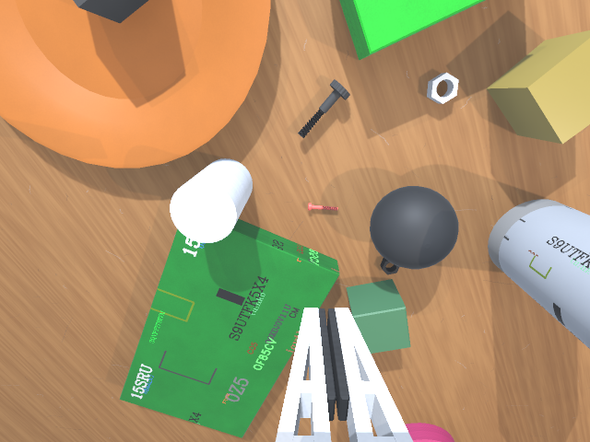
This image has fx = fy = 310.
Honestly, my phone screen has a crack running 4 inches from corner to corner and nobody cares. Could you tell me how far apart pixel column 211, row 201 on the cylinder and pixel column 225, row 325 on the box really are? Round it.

About 5 inches

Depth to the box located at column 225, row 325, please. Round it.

About 10 inches

